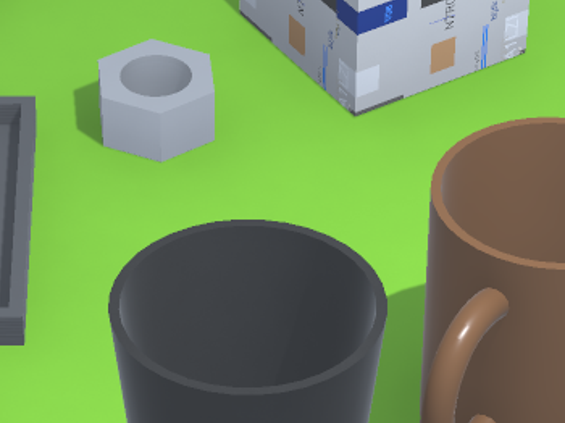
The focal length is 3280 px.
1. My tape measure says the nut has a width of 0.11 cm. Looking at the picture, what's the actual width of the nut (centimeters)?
About 3.8 cm, going by the photo. Is 0.11 cm a typo?
